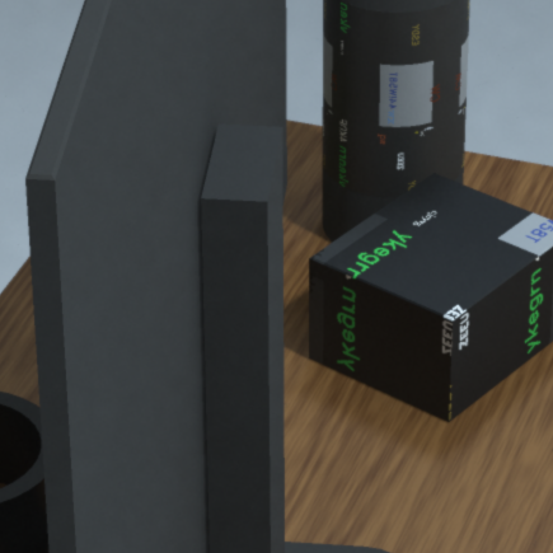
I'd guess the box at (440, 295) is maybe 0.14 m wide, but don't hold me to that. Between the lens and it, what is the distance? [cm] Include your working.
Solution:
Physical size ≈ 13.0 cm
Endpoints: (323, 248), (551, 342)
Apparent size = √((551 − 323)² + (342 − 248)²) = 247 px
Focal length ≈ 2960 px
Depth = focal length × physical size ÷ apparent size = 2960 × 13.0 ÷ 247 = 155.8 cm
